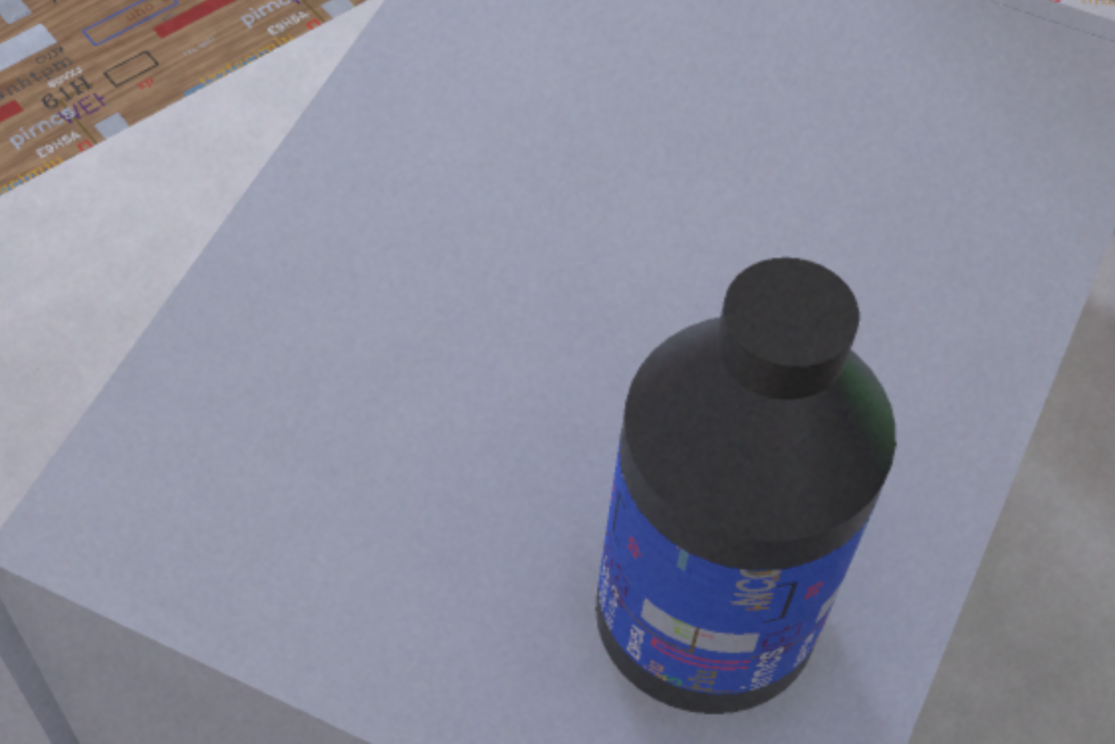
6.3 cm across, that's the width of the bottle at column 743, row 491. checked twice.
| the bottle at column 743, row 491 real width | 6.3 cm |
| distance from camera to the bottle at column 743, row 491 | 38.9 cm |
